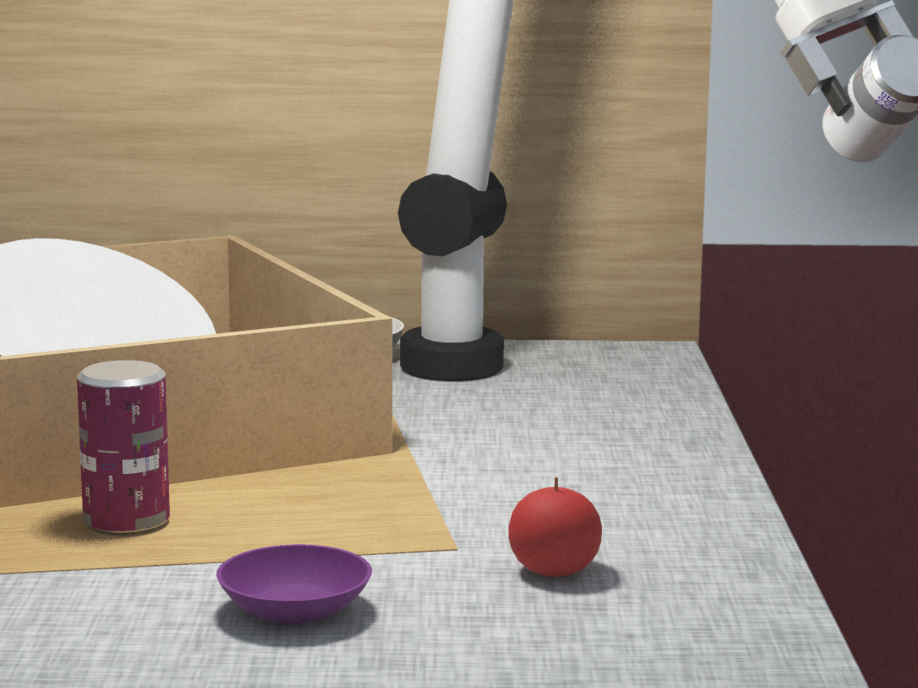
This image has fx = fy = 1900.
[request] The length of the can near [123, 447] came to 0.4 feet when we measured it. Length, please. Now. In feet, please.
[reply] 0.4 feet
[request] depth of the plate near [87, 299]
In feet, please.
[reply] 5.2 feet
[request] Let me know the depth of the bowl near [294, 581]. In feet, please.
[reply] 4 feet
